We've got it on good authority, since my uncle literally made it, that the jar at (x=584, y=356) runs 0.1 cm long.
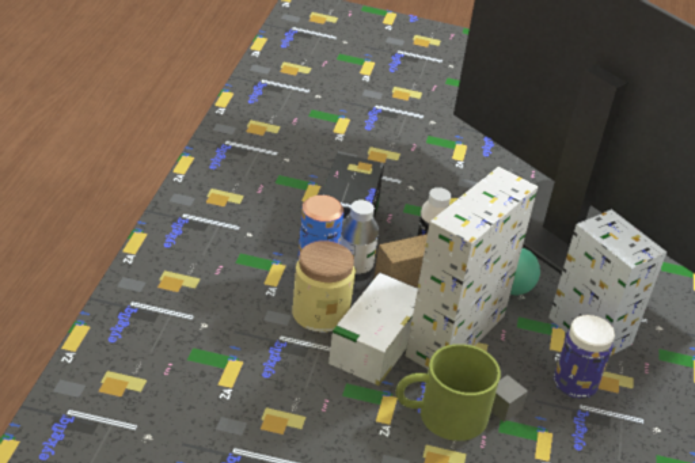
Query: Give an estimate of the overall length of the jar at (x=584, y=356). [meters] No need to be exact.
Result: That 0.1 cm doesn't fit this picture. I'd estimate 0.1 m.
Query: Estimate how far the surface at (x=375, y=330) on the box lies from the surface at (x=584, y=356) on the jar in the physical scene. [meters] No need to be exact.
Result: 0.3 m
